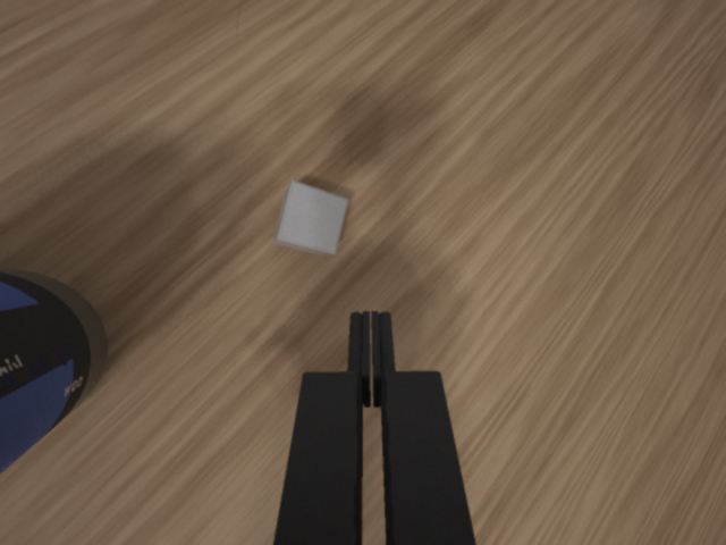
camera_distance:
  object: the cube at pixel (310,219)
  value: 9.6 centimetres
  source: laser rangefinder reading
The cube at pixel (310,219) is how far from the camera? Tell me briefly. You said it's 9.6 centimetres.
